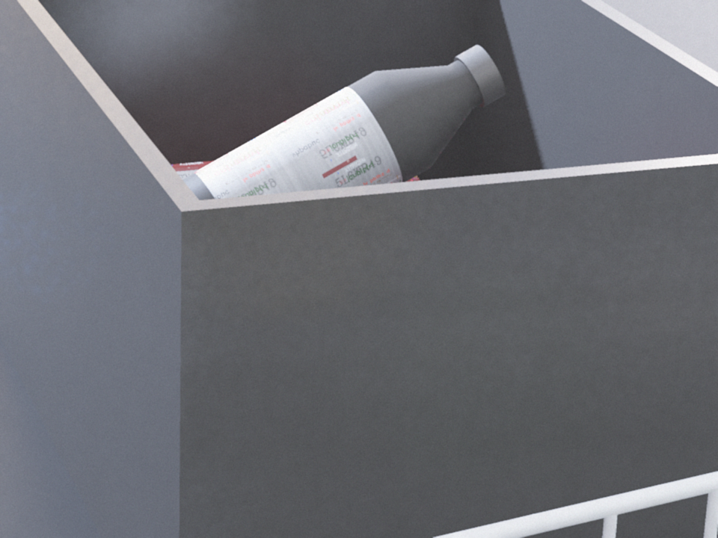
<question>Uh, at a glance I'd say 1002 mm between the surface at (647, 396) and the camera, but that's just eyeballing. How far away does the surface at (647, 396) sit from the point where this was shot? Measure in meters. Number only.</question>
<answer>1.019</answer>
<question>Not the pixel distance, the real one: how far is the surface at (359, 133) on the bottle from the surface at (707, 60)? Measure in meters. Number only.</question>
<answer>0.79</answer>
